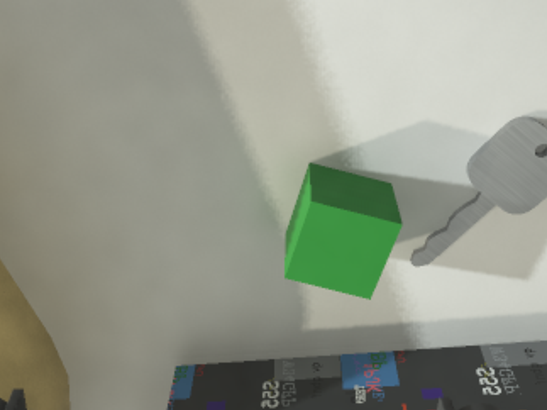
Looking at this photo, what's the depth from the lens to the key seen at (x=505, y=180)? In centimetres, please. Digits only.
21
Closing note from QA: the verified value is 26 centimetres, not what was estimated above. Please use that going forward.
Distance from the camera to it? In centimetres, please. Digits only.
26
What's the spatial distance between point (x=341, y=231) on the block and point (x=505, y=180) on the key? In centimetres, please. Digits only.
6
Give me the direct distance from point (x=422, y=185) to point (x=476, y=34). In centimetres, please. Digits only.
5
